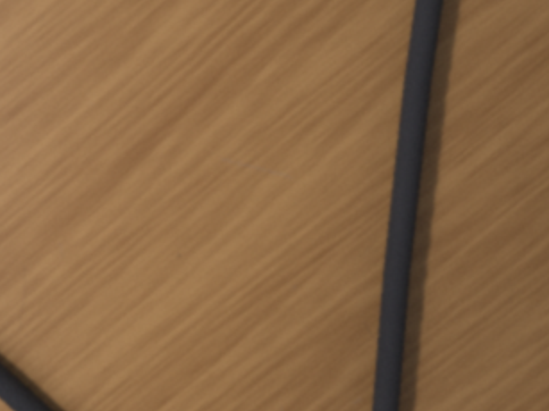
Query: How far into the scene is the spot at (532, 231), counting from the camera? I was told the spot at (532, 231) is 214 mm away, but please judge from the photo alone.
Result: 190 mm
